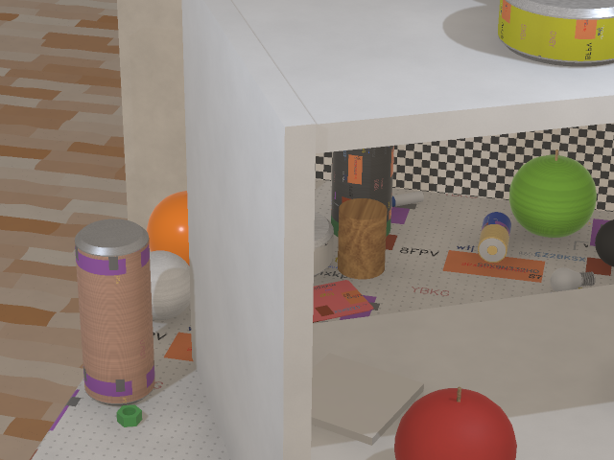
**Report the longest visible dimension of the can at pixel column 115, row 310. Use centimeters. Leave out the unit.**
14

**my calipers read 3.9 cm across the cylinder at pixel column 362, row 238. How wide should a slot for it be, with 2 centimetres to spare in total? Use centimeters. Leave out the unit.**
5.9

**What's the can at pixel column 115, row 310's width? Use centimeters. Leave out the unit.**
5.1

